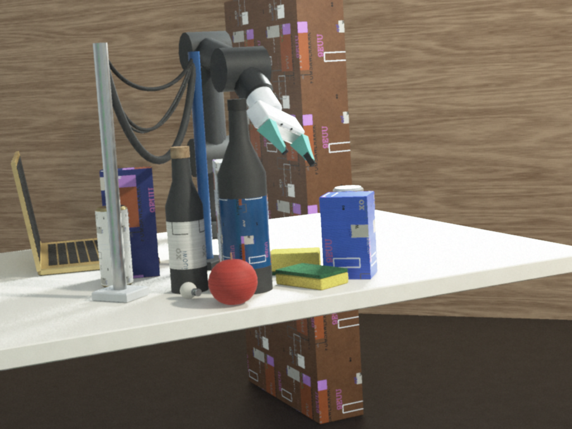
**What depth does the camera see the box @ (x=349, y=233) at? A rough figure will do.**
Somewhere near 165 centimeters.

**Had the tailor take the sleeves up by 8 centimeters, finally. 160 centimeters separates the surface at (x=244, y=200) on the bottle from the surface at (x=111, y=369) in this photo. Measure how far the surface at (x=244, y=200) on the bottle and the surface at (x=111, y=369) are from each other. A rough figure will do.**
160 centimeters

